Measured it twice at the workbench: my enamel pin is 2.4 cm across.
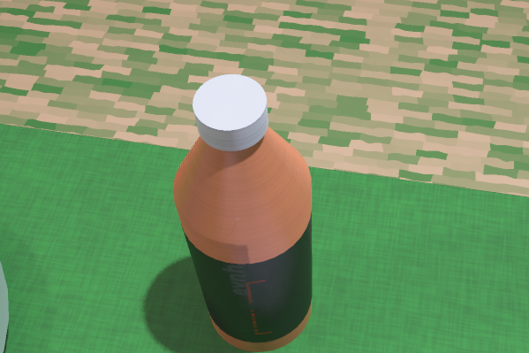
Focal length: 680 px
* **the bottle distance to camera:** 30.4 cm
